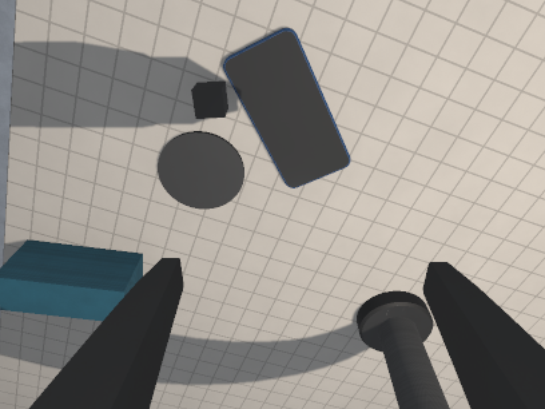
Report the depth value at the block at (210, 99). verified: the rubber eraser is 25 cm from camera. 29.9 cm
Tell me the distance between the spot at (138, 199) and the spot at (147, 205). 1.1 cm
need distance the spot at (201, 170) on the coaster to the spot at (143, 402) 26.8 cm
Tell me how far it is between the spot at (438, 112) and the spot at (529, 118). 8.6 cm
